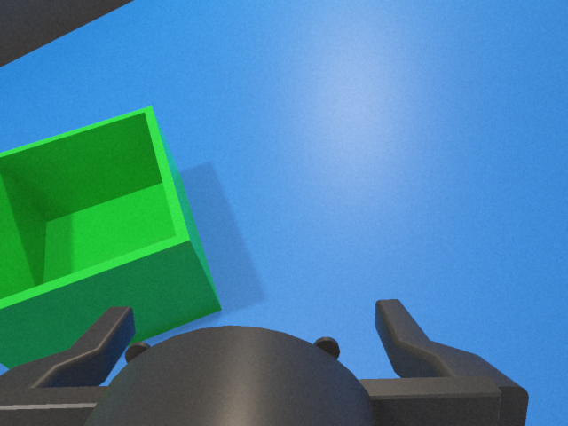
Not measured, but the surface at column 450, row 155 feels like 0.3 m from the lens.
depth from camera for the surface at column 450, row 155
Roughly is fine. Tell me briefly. I'd estimate 0.36 m.
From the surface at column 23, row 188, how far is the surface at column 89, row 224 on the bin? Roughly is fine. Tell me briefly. Looks like 0.06 m.
